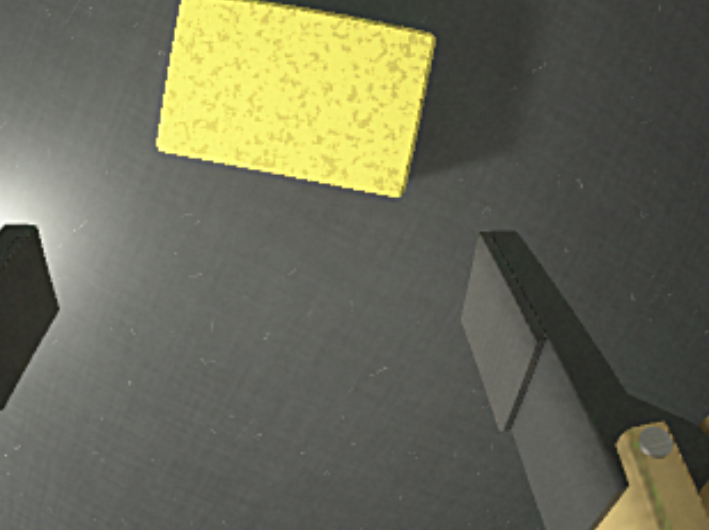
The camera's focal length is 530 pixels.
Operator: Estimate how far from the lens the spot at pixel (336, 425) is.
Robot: 11.7 in
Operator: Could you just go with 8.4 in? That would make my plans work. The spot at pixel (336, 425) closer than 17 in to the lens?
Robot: Yes
